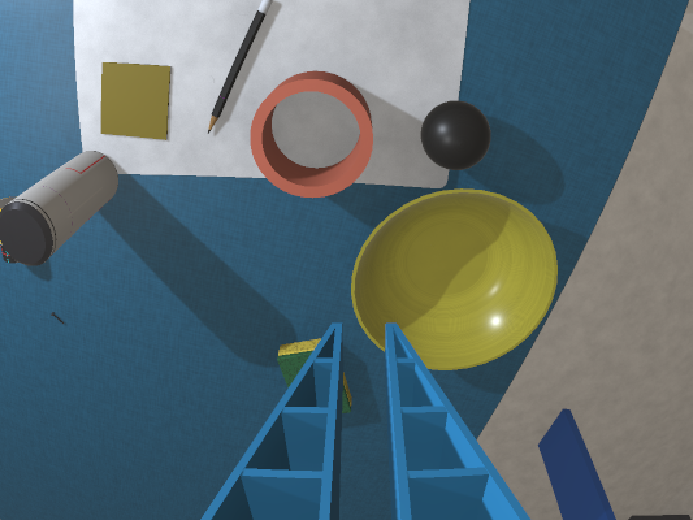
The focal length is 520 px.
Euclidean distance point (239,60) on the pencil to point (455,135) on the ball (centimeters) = 18.4
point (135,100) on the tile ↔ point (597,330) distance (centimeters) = 155.2
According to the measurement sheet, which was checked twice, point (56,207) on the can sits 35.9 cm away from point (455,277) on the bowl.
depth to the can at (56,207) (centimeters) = 34.8
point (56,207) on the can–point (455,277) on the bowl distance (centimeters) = 35.9
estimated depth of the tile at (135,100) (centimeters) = 41.6
